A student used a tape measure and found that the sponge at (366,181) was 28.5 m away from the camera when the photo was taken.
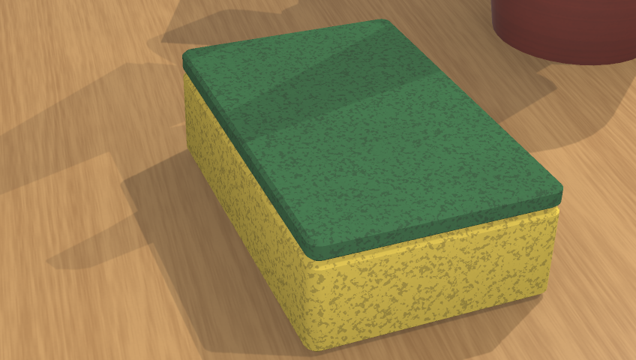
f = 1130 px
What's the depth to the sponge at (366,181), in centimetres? That 28.5 m doesn't fit this picture. I'd estimate 28.5 cm.
